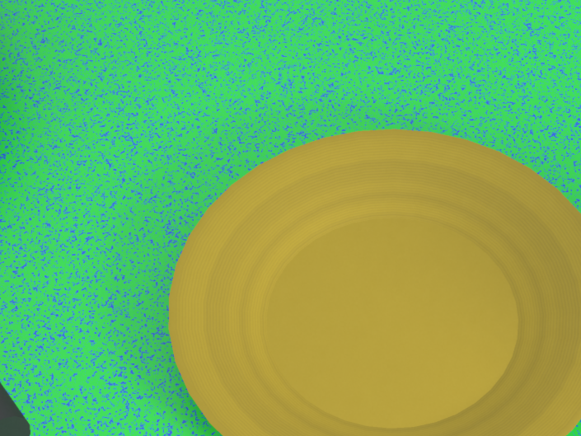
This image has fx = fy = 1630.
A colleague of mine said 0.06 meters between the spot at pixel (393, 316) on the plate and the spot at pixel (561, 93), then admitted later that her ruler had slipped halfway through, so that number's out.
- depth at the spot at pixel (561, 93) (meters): 0.824
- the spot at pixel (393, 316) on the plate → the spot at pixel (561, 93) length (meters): 0.163
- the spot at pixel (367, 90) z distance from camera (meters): 0.831
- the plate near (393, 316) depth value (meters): 0.742
